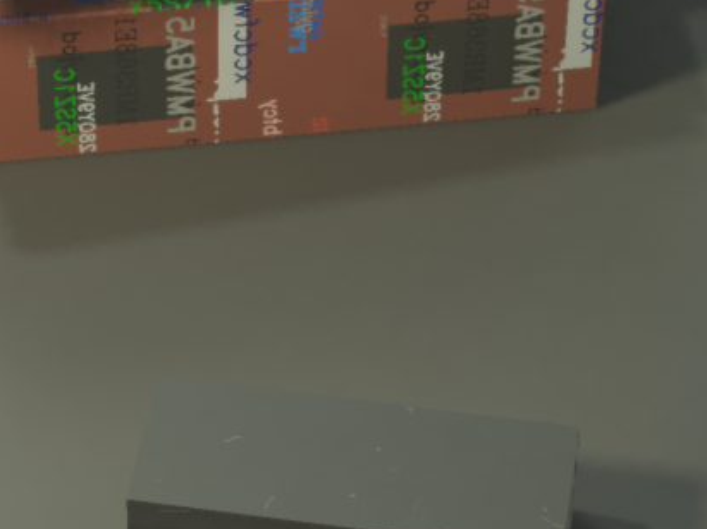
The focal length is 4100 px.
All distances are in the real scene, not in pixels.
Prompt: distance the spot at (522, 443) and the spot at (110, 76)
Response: 15.7 cm.

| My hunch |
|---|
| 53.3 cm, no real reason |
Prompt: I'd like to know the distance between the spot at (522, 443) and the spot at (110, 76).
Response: 15.7 cm.

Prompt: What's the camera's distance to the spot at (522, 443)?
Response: 92.8 cm.

